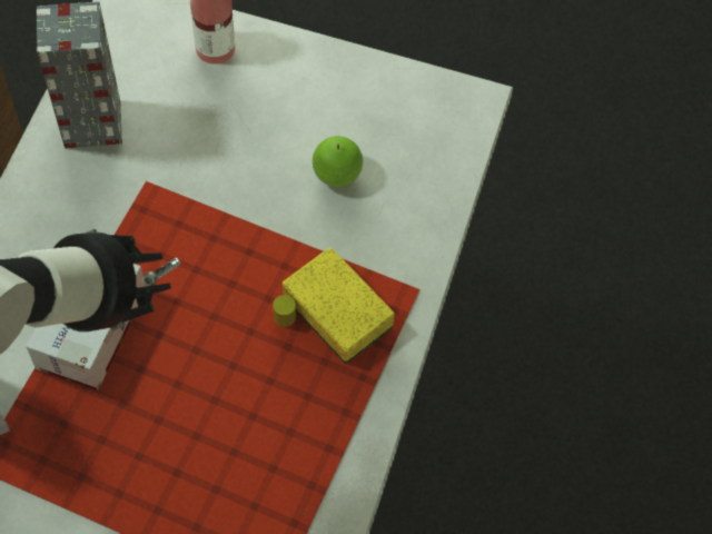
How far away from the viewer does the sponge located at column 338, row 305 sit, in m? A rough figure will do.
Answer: 1.5
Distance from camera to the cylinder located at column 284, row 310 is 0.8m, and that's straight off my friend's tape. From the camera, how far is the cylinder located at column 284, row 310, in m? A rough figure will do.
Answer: 0.8
